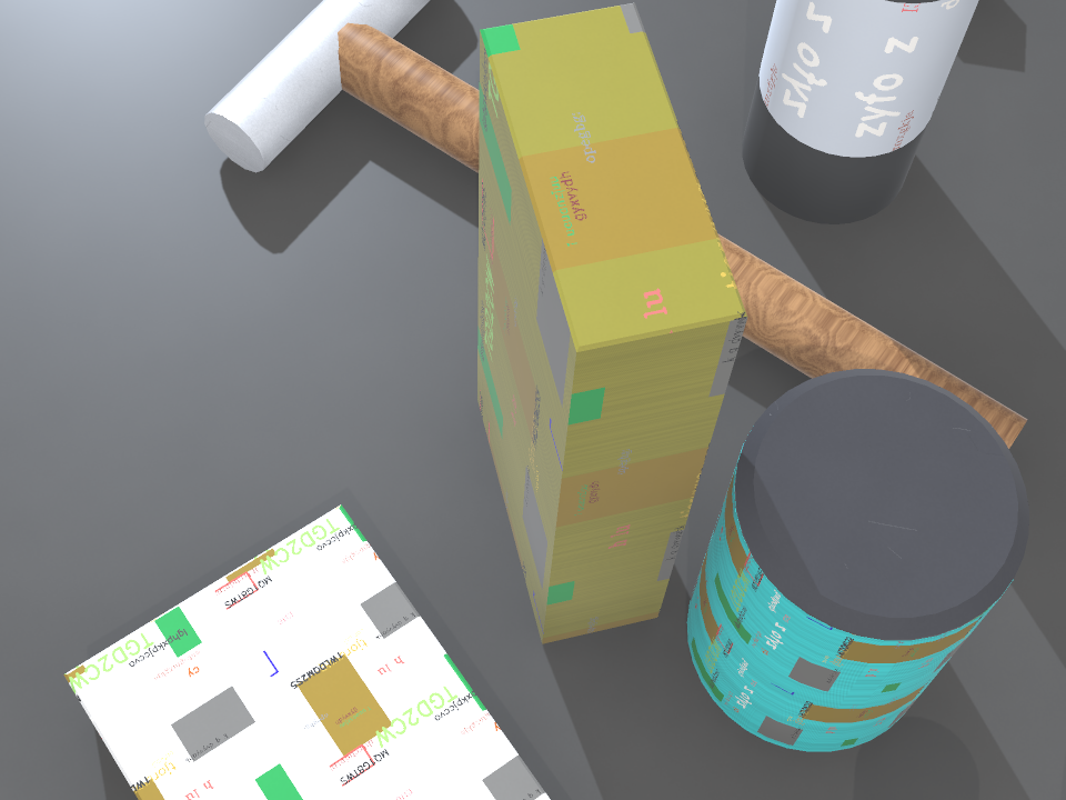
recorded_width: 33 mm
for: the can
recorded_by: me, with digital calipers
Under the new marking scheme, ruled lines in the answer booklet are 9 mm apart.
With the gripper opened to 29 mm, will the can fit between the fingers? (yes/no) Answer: No
